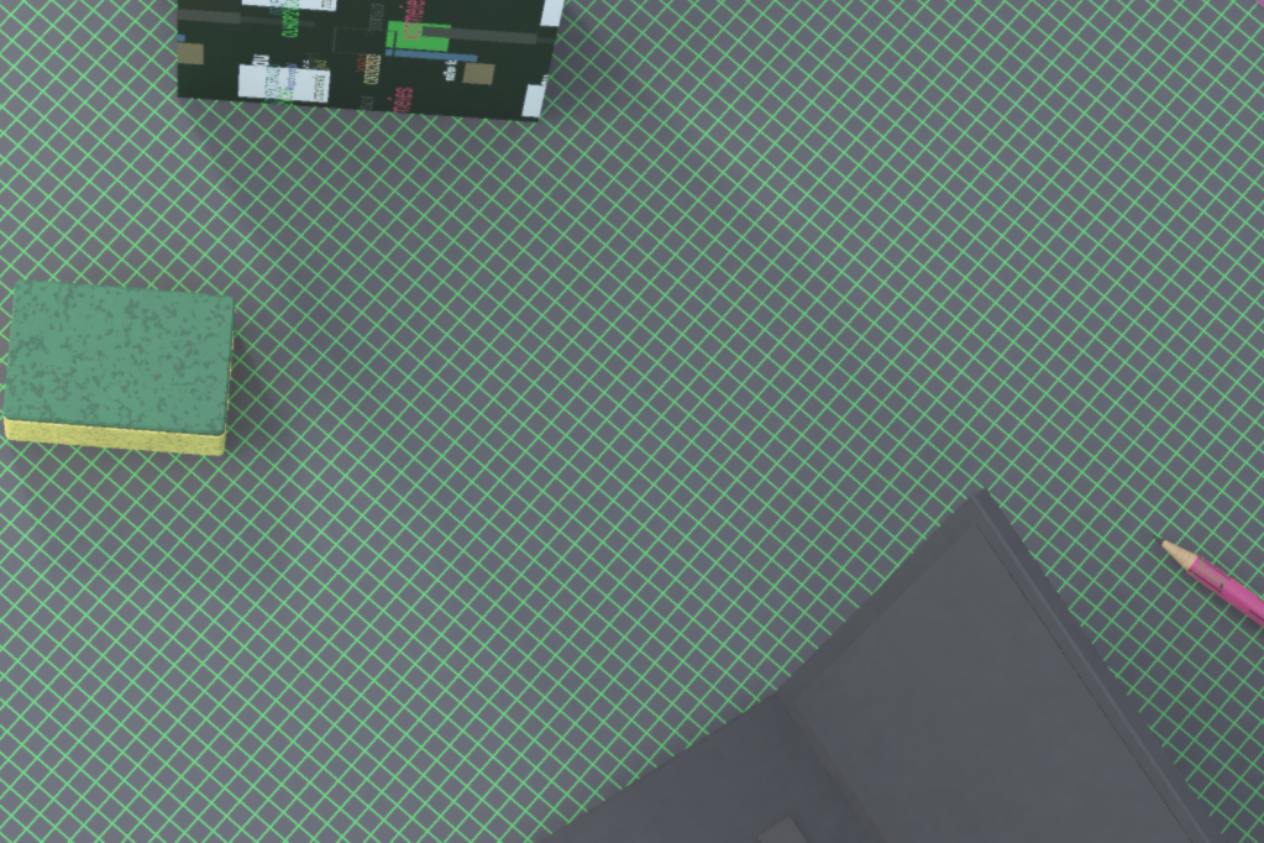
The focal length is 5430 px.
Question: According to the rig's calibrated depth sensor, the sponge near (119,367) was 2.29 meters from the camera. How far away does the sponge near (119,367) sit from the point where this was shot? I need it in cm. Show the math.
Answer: Distance from the camera = 229.0 cm (from the question)
There's nothing to calculate: the depth is 229.0 cm.
